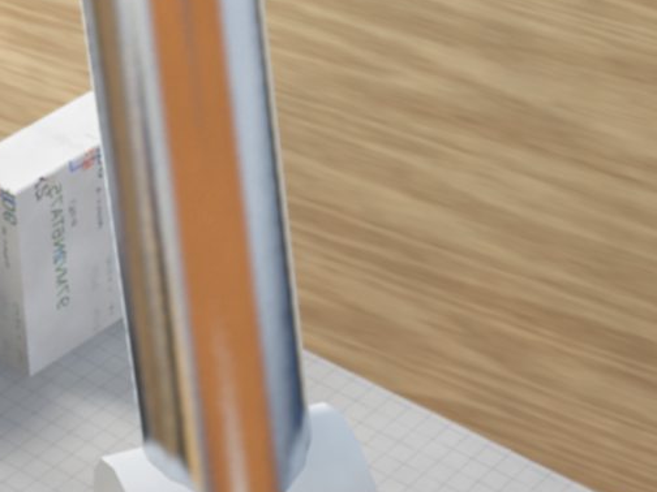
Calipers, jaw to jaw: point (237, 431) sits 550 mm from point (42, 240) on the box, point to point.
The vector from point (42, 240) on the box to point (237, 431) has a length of 550 mm.
